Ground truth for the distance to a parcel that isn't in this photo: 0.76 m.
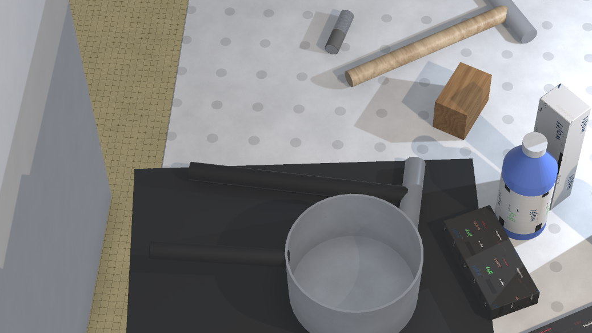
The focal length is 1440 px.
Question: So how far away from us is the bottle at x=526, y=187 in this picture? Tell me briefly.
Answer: The bottle at x=526, y=187 is at a depth of 1.78 m.

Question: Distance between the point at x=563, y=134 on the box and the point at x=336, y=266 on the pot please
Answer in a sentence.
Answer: The vector from the point at x=563, y=134 on the box to the point at x=336, y=266 on the pot has a length of 0.33 m.

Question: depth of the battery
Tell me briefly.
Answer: The camera is separated from the battery by 2.07 m.

